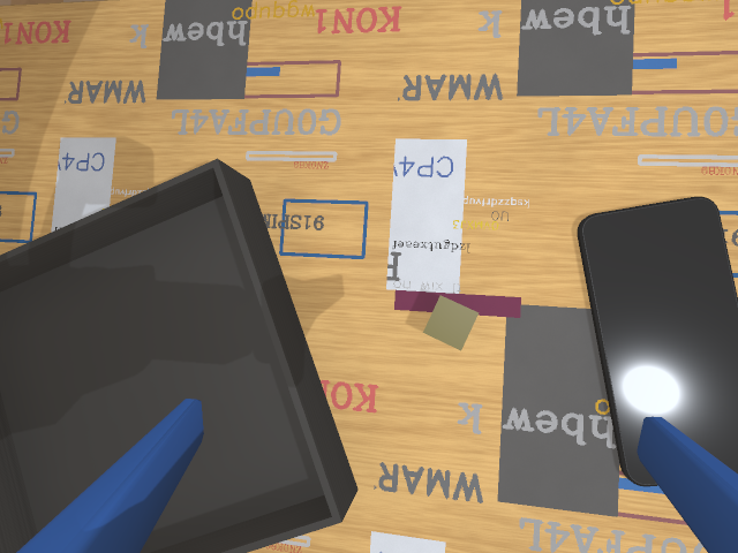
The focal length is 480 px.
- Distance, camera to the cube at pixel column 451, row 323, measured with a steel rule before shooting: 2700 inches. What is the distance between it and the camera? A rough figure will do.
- Roughly 11 inches. The 2700 inches figure must have the wrong number or unit.
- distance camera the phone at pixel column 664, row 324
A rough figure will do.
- 11 inches.
